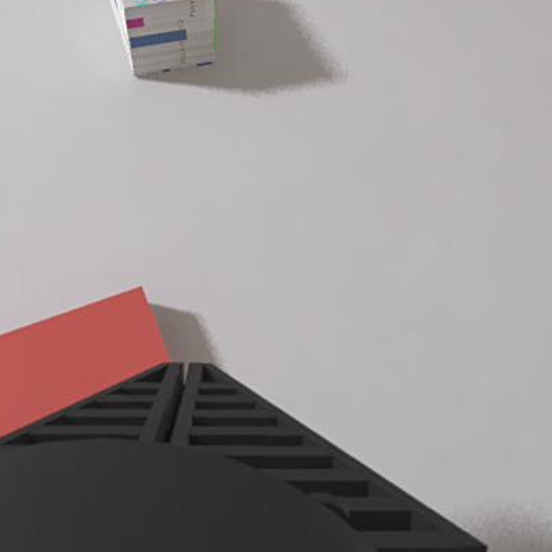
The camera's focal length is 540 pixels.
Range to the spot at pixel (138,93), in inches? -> 8.5 inches
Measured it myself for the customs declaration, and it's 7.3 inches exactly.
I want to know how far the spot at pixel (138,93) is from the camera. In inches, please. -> 7.3 inches
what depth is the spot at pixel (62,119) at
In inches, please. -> 6.9 inches
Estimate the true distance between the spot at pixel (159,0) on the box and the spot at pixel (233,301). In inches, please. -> 4.1 inches
